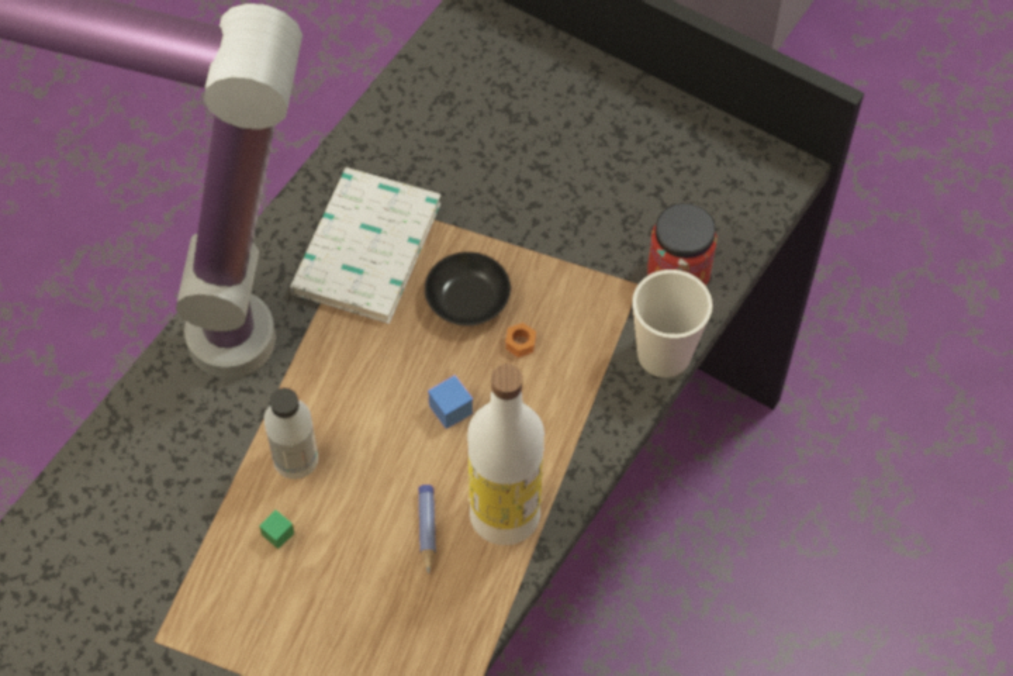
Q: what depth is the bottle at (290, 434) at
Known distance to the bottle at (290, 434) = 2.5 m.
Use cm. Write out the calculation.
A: Depth ≈ 250.0 cm (given)
No estimate is needed, so the answer is 250.0 cm.
